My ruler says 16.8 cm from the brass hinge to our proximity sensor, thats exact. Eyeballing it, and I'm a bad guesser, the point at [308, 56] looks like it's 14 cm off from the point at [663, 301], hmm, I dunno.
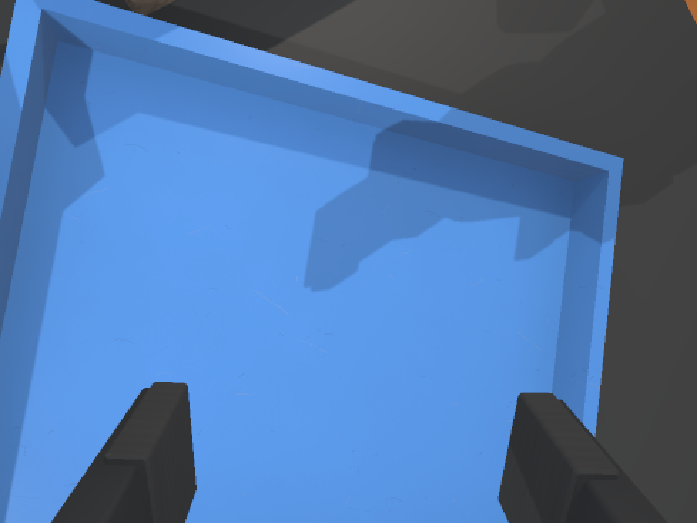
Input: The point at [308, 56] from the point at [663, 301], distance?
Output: Approx. 18.1 cm
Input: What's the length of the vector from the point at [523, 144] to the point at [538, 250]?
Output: Approx. 4.3 cm
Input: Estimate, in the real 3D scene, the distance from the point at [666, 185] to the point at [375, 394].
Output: Approx. 16.3 cm
